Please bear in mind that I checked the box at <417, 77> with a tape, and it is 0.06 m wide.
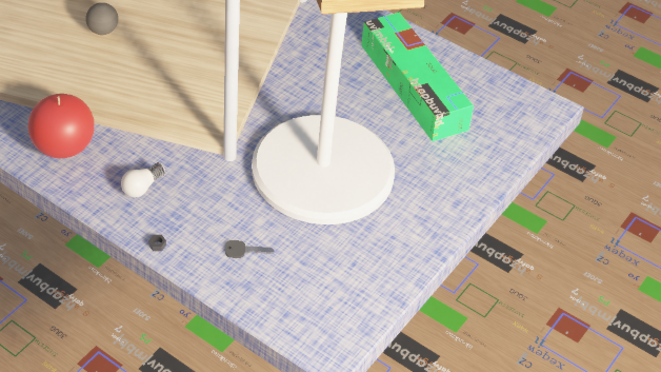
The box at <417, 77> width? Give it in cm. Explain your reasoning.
Real size = 6.0 cm (given)
No estimate is needed, so the answer is 6.0 cm.
